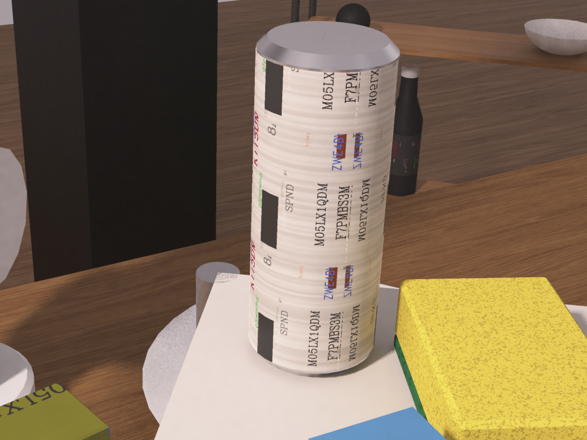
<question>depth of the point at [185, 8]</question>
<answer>Close to 202.1cm.</answer>
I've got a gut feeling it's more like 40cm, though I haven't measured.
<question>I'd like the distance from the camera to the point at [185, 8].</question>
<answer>I'd say 202.1cm.</answer>
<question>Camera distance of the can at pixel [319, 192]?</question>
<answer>Looks like 37cm.</answer>
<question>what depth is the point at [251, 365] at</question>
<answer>It's roughly 41.5cm from the lens.</answer>
